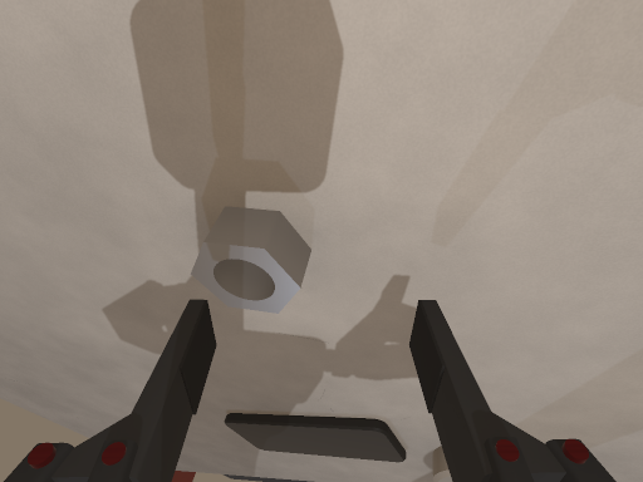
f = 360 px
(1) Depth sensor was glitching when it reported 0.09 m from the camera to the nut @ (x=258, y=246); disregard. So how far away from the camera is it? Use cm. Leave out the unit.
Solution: 12.2
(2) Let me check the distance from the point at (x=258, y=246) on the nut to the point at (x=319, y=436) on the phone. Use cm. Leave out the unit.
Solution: 22.6
